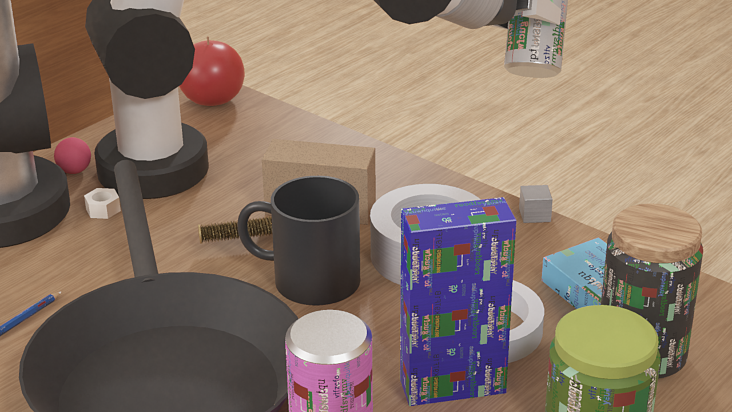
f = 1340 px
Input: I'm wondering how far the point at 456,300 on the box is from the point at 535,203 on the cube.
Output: 30.7 centimeters
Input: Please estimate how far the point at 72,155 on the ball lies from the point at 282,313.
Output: 38.7 centimeters
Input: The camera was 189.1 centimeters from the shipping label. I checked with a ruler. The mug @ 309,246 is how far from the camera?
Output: 121.8 centimeters
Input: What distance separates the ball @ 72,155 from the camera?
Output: 143.9 centimeters
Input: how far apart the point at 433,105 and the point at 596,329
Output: 214.1 centimeters
